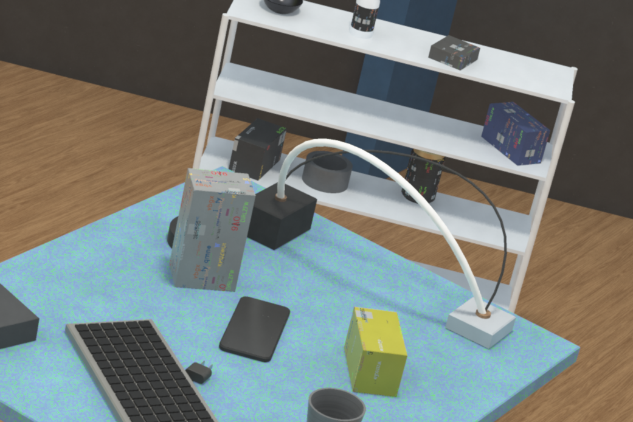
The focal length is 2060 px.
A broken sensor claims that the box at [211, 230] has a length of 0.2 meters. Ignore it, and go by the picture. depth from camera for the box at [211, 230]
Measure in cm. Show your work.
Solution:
True span ≈ 18.1 cm
Opposite edges: (200, 289), (223, 171)
Span in the image = √((223 - 200)² + (289 - 171)²) = 120 px
Distance from the camera = focal length · true span / span in the image = 2060 · 18.1 / 120 = 310.7 cm
